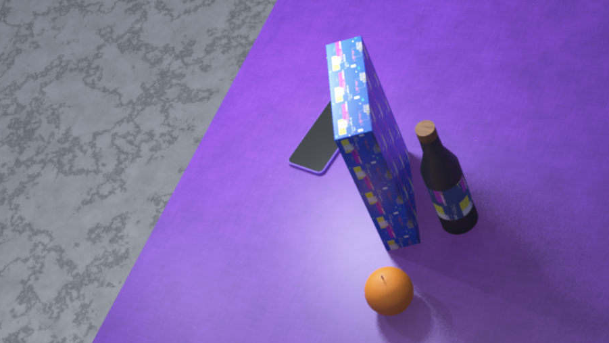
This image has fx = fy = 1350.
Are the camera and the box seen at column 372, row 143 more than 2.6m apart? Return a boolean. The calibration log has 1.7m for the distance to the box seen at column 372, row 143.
False.
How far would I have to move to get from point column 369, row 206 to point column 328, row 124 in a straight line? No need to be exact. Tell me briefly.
0.3m
